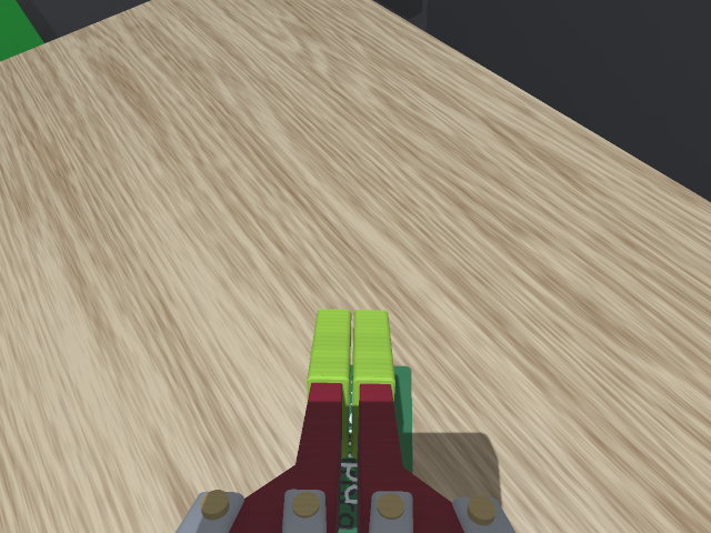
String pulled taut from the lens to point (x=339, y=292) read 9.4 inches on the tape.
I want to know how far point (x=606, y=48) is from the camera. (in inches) around 18.5 inches
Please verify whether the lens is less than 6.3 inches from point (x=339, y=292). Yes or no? no
